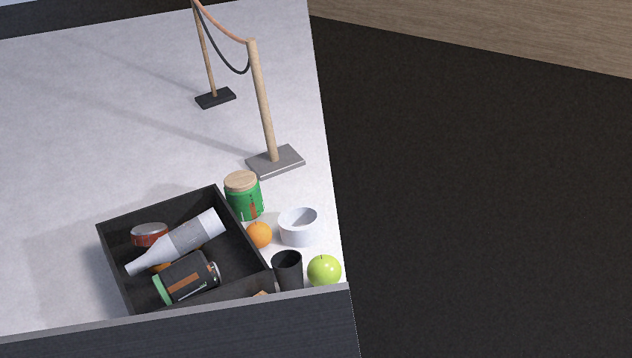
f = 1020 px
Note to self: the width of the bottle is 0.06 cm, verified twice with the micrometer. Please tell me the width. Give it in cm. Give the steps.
0.06 cm can't be right, so I'll go by the picture.
Depth ≈ 223.2 cm
Opposite edges: (167, 233), (180, 256)
Size in the image = √((180 - 167)² + (256 - 233)²) = 26 px
Physical size = depth × size in the image / focal length = 223.2 × 26 / 1020 = 5.7 cm
